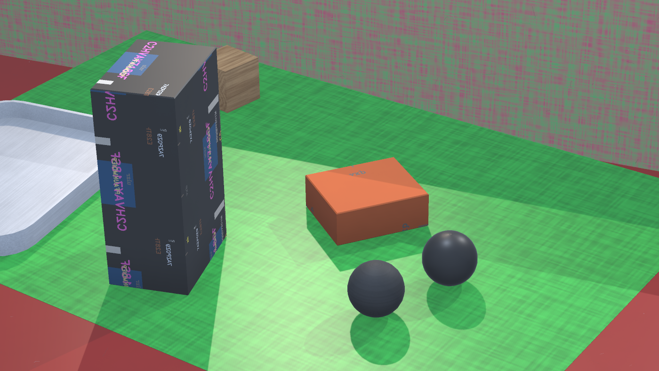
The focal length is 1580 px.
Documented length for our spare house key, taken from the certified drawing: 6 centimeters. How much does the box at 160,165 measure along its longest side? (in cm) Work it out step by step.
Distance: about 120.9 cm
Endpoints: (151, 40), (165, 291)
Apparent span = sqrt((165 - 151)^2 + (291 - 40)^2) = 251 px
True span = distance * apparent span / focal length = 120.9 * 251 / 1580 = 19.2 cm
